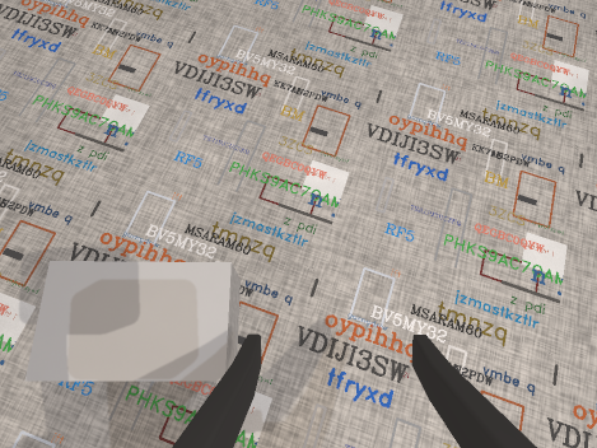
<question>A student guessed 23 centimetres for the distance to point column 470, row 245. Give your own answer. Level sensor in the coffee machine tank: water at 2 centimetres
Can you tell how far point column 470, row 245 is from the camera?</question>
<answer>25.4 centimetres.</answer>
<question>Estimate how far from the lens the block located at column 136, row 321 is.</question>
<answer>18.2 centimetres.</answer>
